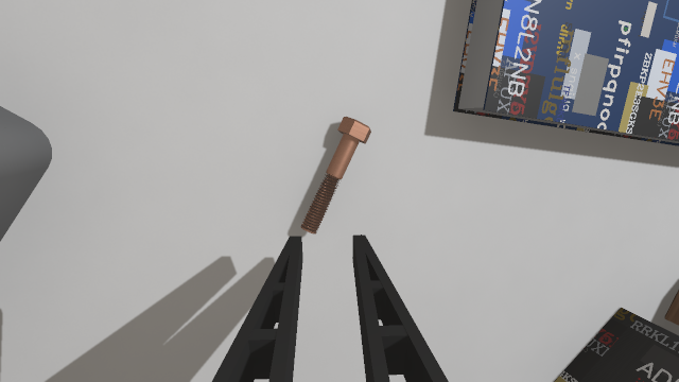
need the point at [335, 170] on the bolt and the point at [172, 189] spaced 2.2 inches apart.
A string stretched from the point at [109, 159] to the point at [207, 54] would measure 2.2 inches.
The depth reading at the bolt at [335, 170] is 5.9 inches.
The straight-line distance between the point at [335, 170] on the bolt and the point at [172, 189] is 2.7 inches.
